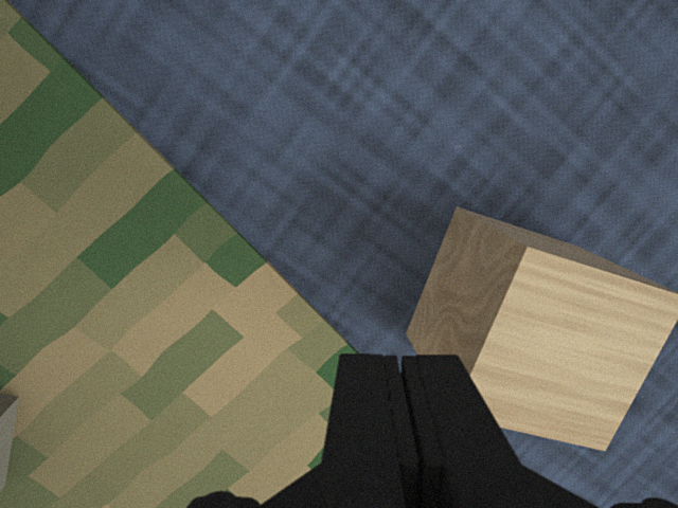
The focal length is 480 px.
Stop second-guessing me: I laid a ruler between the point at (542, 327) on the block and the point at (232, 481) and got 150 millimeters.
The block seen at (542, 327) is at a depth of 144 millimeters.
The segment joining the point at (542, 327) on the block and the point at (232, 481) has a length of 150 millimeters.
